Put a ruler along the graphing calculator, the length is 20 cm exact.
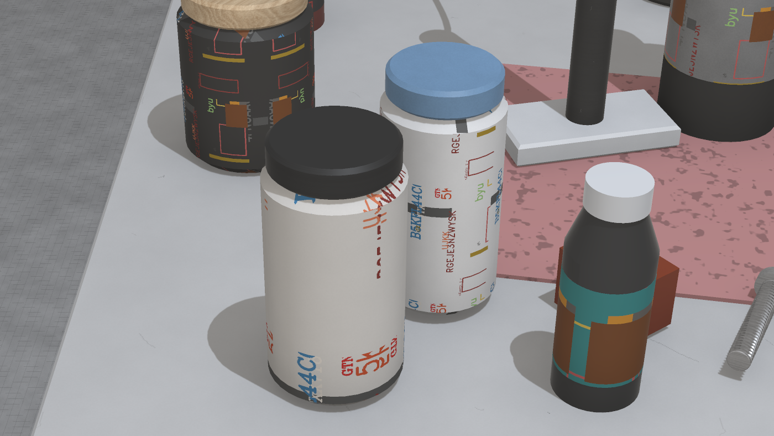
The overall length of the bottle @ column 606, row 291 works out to 12 cm.
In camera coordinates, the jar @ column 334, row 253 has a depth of 58.4 cm.
